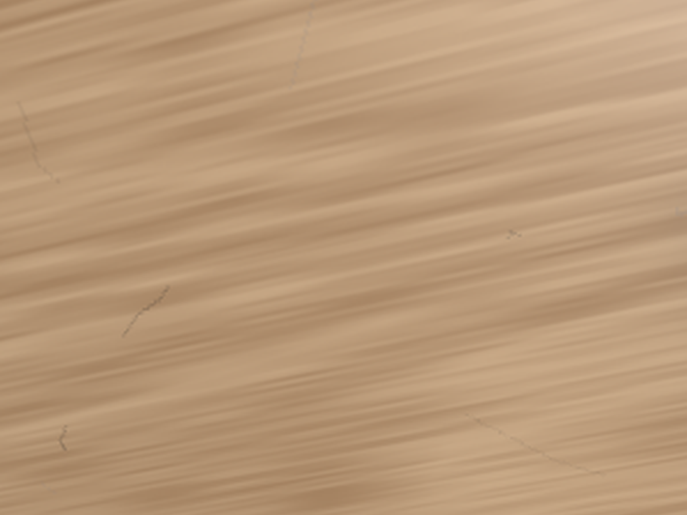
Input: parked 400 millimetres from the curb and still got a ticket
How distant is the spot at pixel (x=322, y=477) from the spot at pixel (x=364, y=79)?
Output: ~81 millimetres
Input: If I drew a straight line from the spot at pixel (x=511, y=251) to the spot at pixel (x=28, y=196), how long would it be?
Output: ~72 millimetres
